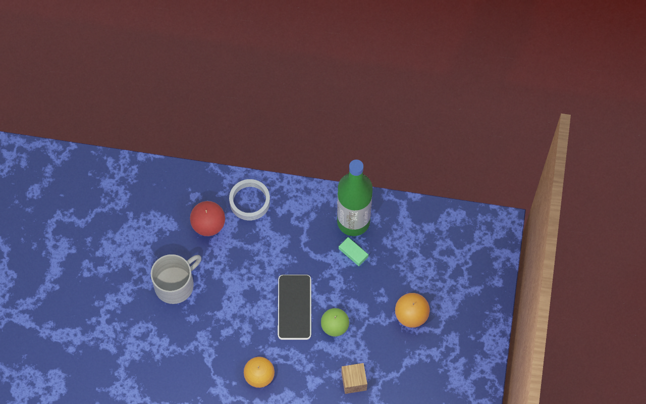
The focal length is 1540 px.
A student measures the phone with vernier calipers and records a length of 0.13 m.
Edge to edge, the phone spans 0.06 m.
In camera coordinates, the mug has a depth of 3.01 m.
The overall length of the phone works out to 0.13 m.
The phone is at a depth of 2.98 m.
